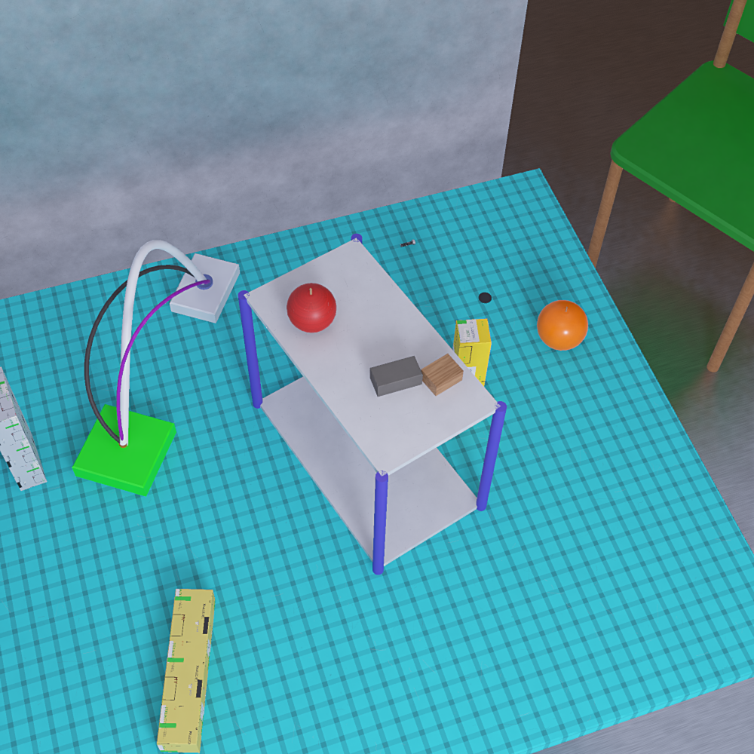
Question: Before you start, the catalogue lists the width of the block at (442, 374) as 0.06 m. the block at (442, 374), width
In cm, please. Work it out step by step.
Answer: Real span ≈ 6.0 cm, as given
No estimate is needed, so the answer is 6.0 cm.
